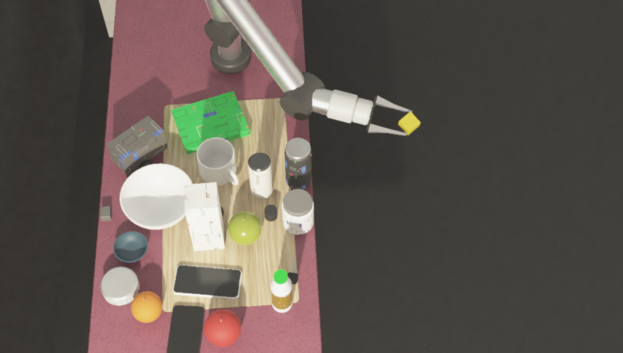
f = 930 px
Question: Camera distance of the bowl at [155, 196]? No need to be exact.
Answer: 2.3 m.

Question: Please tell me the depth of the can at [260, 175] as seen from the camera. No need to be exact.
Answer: 2.2 m.

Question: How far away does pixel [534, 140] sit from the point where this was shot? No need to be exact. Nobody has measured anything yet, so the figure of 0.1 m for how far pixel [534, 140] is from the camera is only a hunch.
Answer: 3.3 m.

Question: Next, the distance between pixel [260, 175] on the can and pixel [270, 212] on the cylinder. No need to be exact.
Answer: 0.1 m.

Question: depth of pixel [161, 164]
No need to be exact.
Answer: 2.2 m.

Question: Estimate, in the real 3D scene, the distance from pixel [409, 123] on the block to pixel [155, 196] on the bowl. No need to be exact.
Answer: 0.6 m.

